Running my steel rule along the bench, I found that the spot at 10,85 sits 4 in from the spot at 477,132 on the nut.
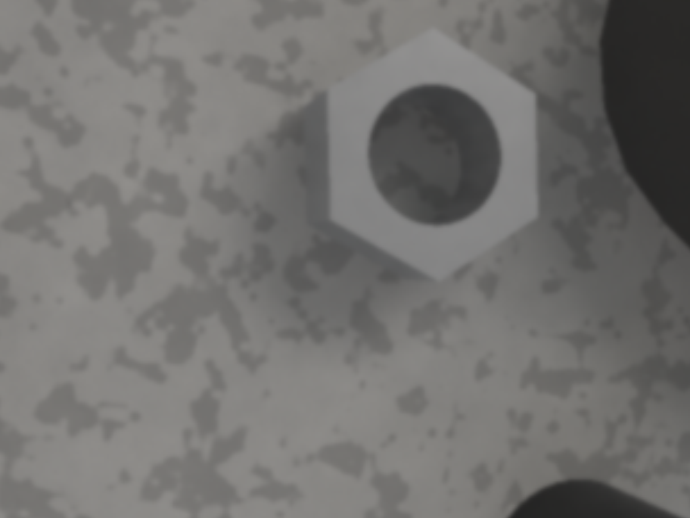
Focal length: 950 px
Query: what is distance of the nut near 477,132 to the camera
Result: 8 in
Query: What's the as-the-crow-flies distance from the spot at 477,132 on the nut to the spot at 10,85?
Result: 4 in
